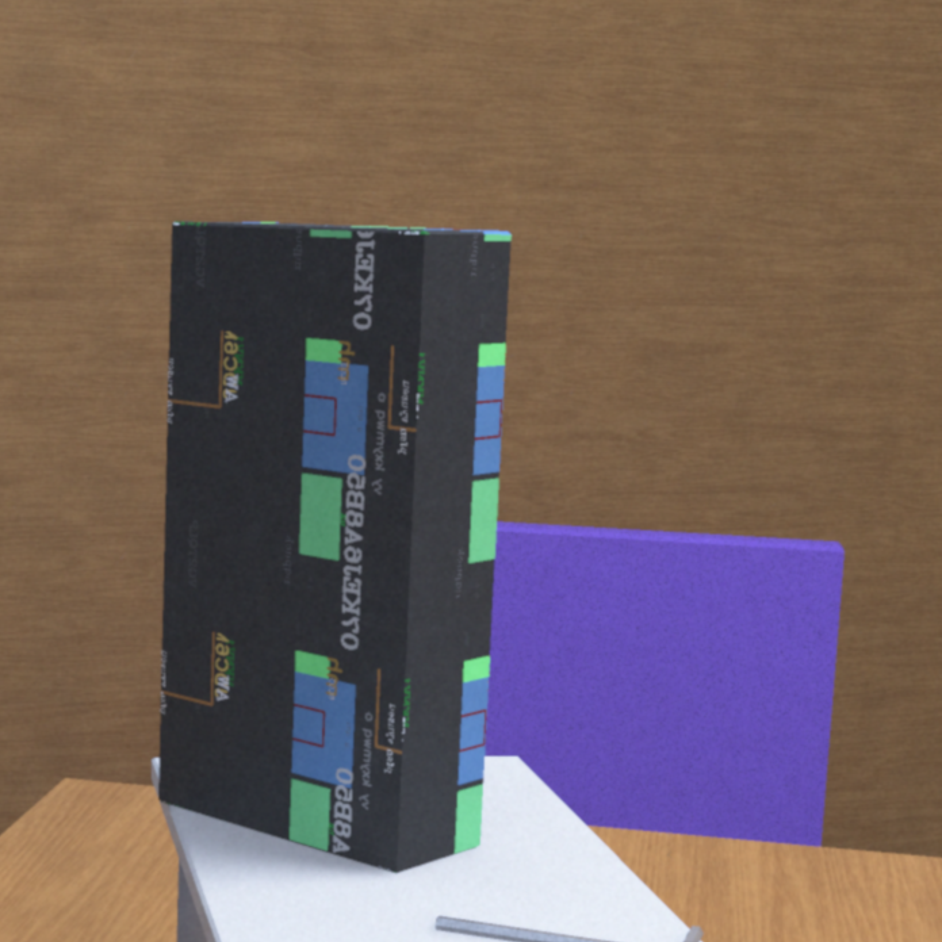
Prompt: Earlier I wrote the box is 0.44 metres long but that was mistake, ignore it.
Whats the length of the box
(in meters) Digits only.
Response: 0.172

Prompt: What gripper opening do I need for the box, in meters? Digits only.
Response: 0.098

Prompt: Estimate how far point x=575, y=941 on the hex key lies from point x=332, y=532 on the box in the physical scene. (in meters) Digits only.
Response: 0.129

